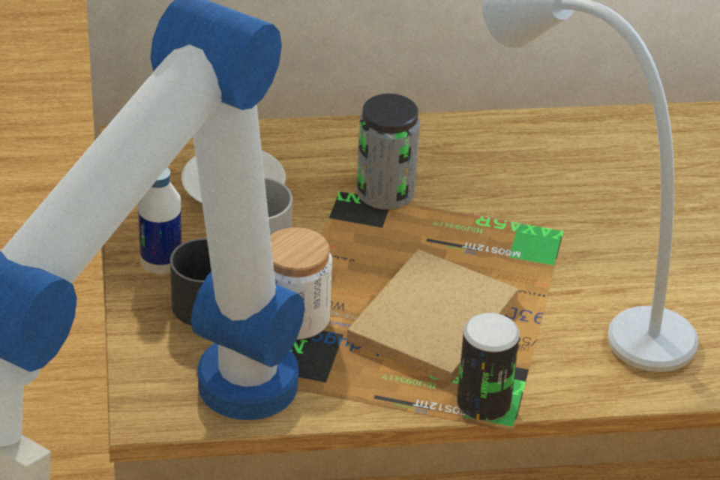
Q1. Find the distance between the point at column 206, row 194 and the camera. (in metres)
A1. approx. 2.16m

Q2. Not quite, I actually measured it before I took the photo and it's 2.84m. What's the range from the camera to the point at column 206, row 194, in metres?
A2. 2.84m

